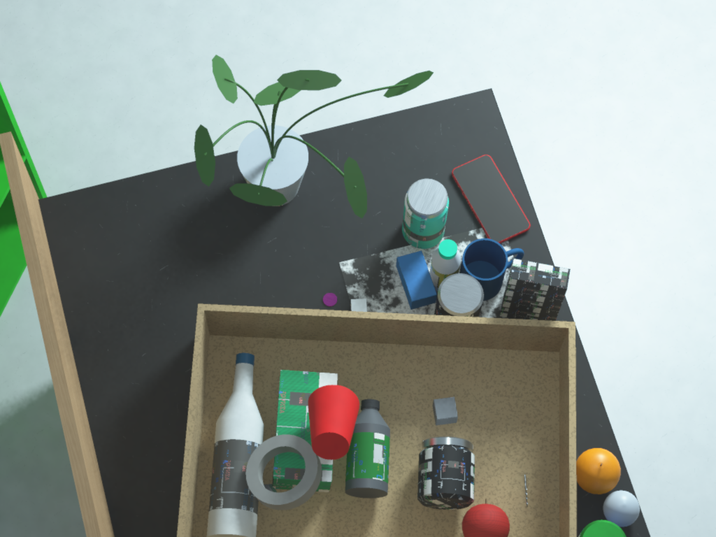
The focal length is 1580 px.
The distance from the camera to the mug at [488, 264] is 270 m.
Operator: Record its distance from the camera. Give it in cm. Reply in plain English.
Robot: I think there's been a mix-up: it looks like 267 cm, not 270 m.
